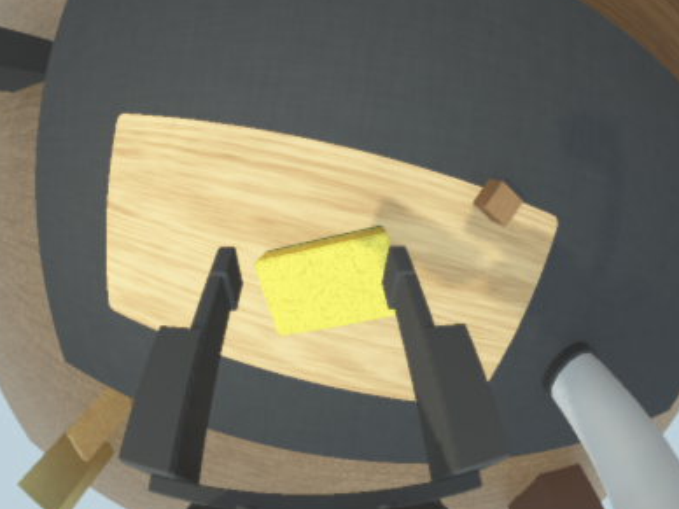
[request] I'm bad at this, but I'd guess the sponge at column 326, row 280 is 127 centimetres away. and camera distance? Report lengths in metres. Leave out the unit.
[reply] 0.24
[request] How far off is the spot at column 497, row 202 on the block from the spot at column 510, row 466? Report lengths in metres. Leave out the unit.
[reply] 2.2
